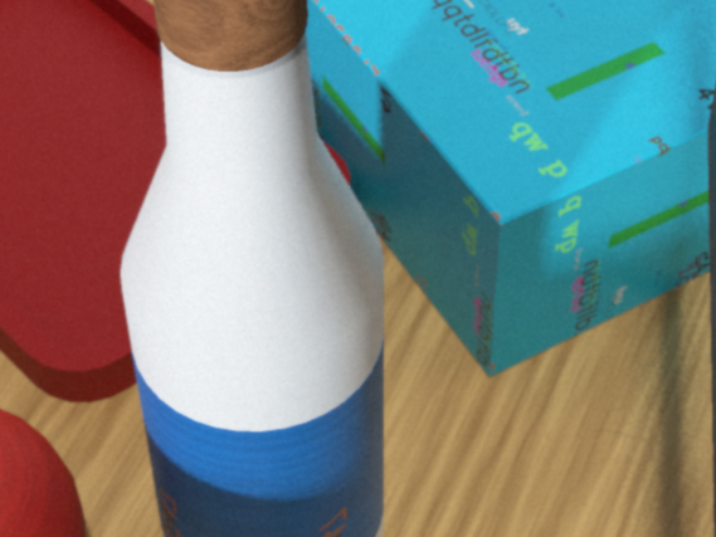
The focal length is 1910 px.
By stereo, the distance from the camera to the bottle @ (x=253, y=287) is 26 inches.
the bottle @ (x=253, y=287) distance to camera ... 26 inches
